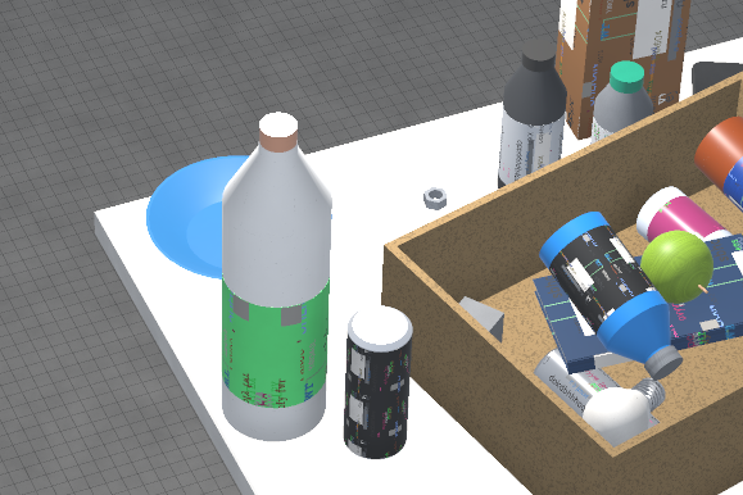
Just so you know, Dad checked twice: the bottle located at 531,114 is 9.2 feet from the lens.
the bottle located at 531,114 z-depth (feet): 9.2
